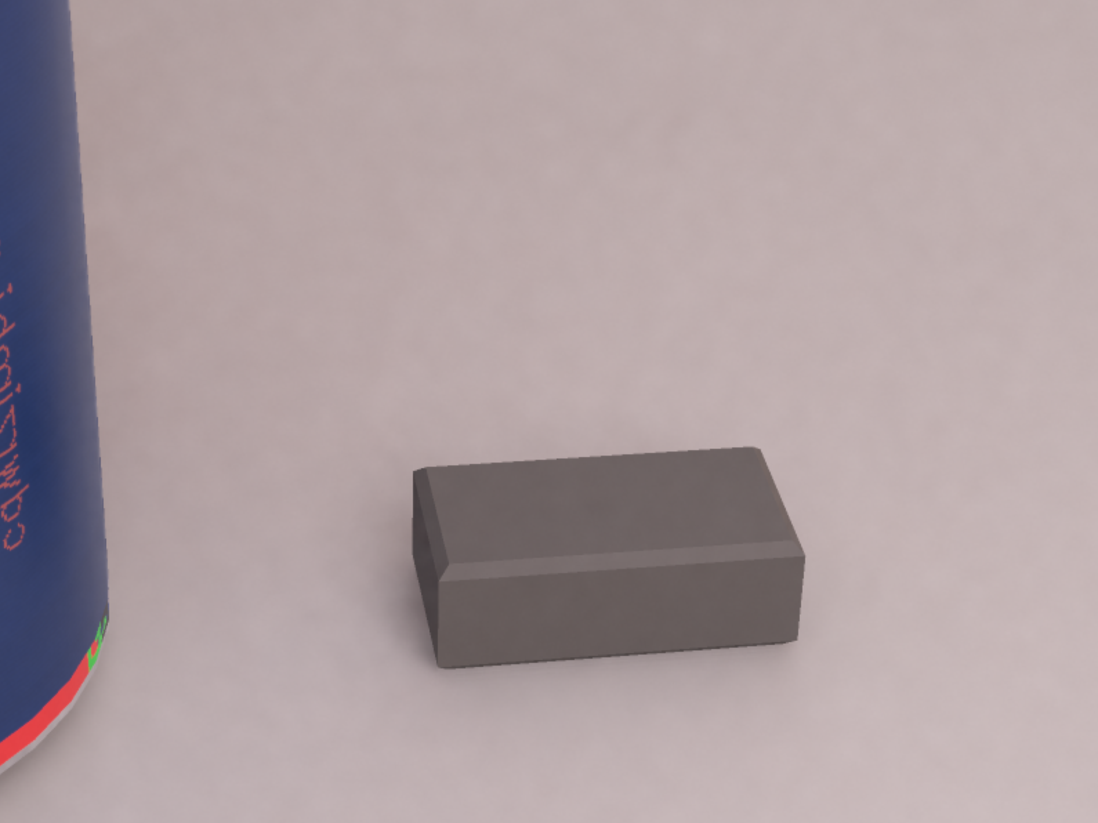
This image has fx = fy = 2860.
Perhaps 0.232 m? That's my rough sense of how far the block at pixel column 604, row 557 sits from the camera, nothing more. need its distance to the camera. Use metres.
0.274
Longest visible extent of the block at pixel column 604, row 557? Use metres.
0.037
